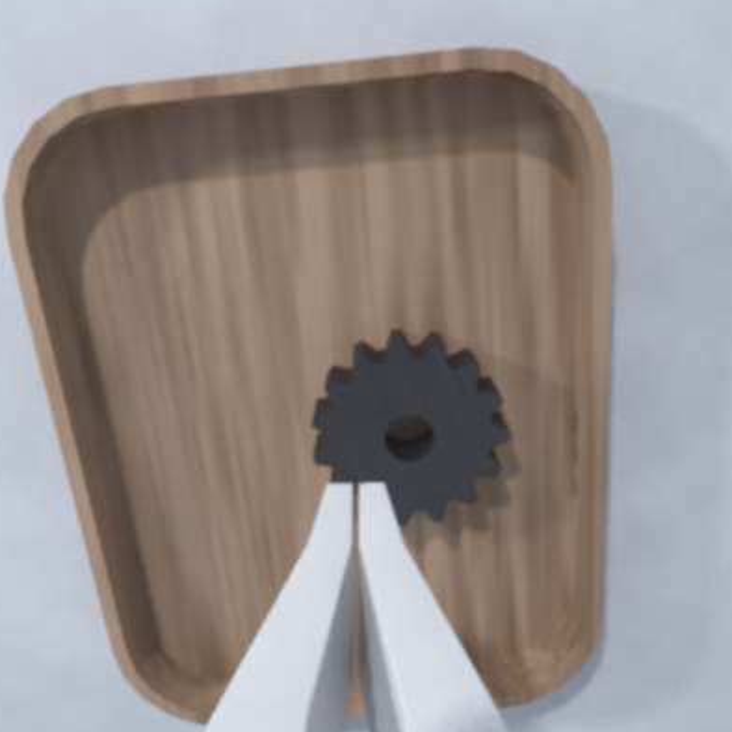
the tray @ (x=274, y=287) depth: 18 centimeters
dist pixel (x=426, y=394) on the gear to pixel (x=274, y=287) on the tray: 5 centimeters
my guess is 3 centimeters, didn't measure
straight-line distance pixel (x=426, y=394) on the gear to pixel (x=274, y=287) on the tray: 5 centimeters
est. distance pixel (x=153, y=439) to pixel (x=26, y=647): 9 centimeters
